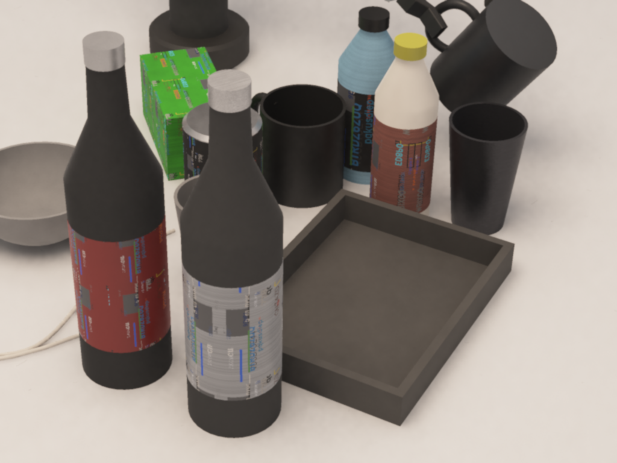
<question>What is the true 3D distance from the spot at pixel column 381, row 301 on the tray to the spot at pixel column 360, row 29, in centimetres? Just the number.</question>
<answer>27.2</answer>
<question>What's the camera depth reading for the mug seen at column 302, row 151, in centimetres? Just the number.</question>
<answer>130.4</answer>
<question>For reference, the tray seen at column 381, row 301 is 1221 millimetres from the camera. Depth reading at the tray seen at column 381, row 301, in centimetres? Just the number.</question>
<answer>122.1</answer>
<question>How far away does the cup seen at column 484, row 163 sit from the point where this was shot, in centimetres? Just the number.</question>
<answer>125.3</answer>
